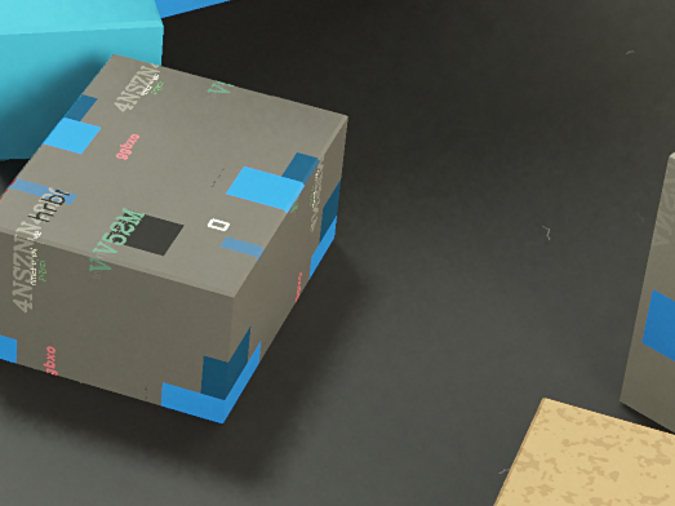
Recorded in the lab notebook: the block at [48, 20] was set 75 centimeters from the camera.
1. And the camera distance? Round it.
75 centimeters.
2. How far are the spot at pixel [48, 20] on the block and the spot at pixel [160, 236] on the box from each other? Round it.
10 centimeters.
